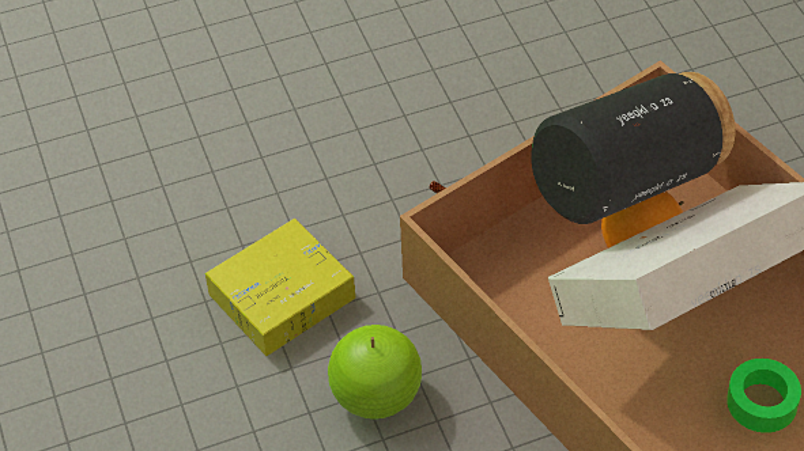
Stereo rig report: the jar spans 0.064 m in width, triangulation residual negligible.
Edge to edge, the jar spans 0.064 m.
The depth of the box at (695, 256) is 0.947 m.
